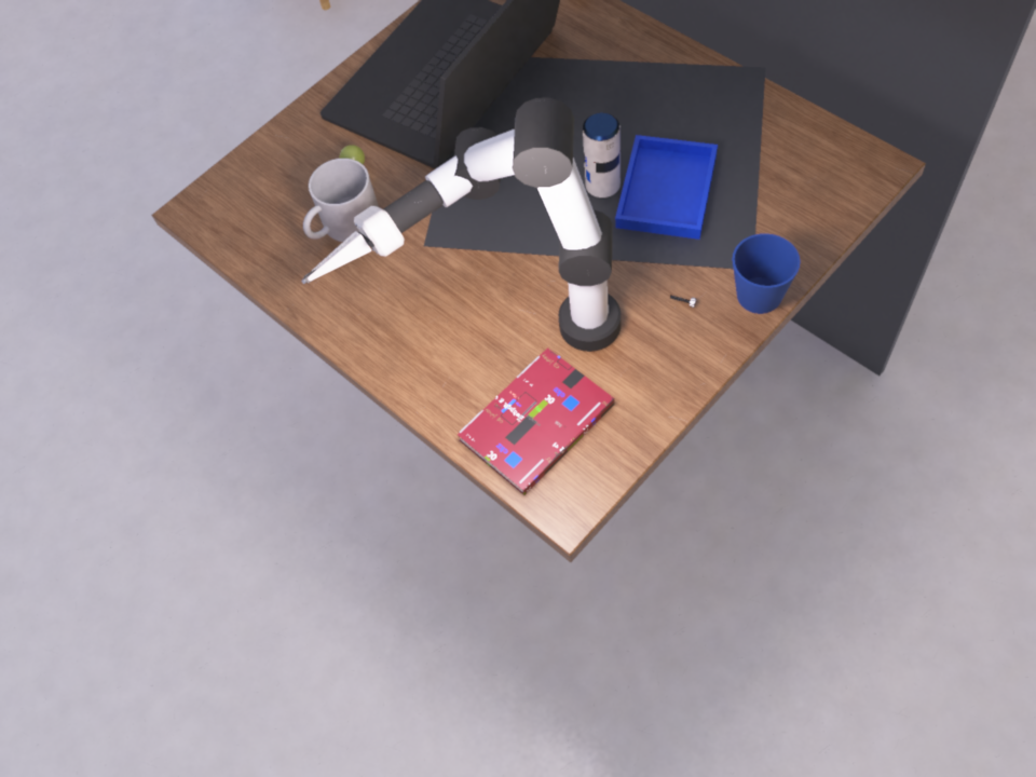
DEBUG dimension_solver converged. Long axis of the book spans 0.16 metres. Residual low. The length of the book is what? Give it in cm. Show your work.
Physical span ≈ 16.0 cm, as given
Answer: 16.0 cm
